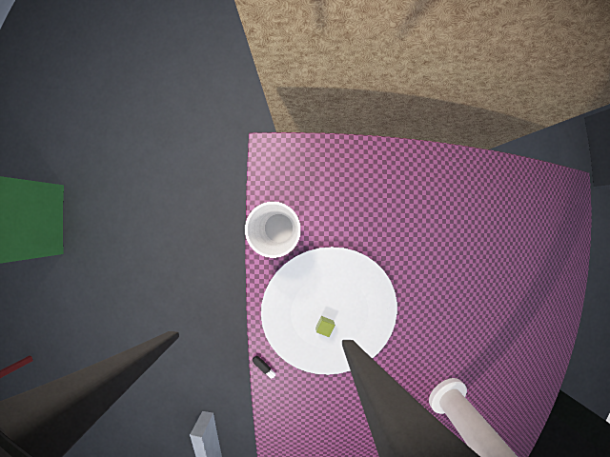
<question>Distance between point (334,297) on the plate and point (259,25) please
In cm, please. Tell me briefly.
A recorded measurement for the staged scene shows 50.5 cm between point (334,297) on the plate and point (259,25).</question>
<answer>Based on your figure, 50.5 cm.</answer>
